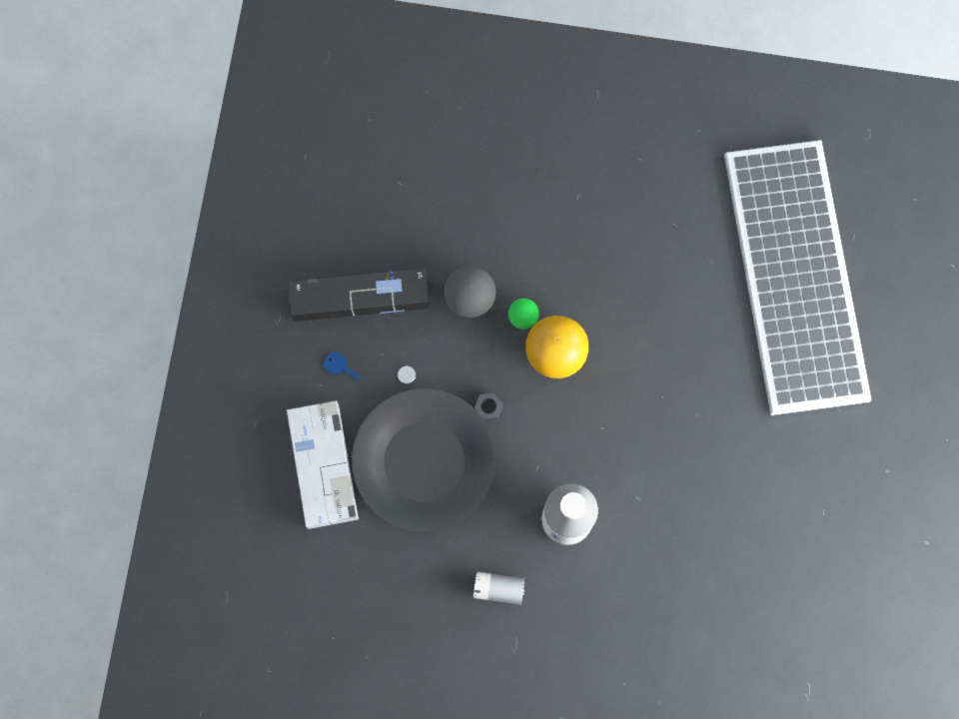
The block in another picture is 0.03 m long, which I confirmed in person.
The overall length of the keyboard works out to 0.36 m.
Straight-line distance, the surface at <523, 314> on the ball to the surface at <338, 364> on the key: 0.25 m.
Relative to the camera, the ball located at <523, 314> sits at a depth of 2.01 m.
